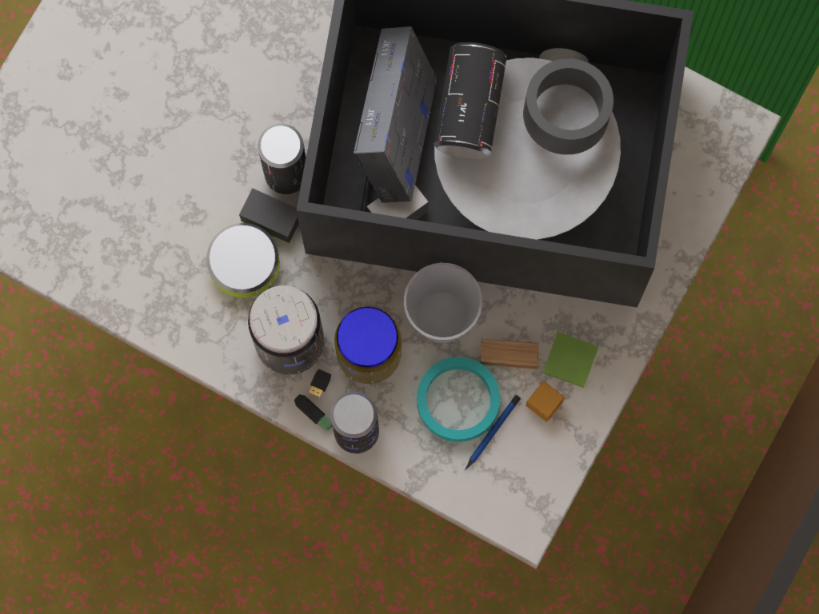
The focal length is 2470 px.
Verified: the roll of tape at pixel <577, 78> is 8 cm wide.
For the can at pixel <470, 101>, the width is 5 cm.
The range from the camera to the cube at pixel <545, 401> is 238 cm.
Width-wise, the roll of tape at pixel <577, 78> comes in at 8 cm.
